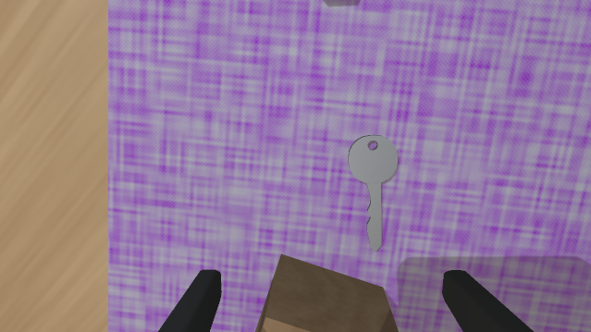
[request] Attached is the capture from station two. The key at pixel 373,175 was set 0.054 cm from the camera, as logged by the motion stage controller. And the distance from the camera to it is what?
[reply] Roughly 14.7 cm. The 0.054 cm figure must have the wrong number or unit.
